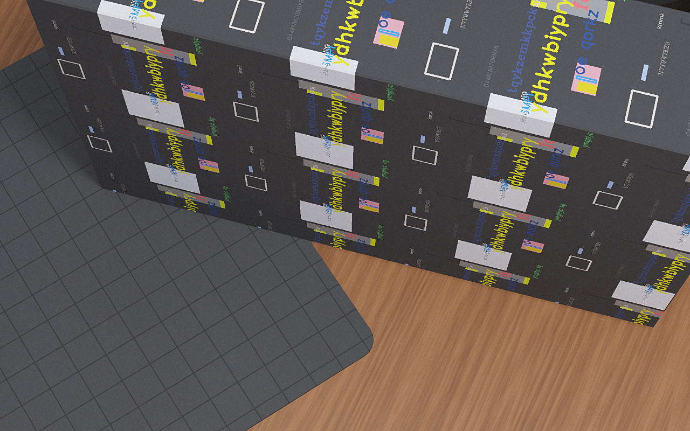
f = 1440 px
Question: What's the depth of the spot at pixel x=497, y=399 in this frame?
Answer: Close to 707 mm.

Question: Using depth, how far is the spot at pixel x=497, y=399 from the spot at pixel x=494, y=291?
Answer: Estimated: 56 mm.

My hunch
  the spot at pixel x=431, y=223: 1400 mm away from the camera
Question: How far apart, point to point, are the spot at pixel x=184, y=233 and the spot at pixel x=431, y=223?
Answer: It's about 140 mm.

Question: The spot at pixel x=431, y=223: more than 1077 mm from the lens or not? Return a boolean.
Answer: False

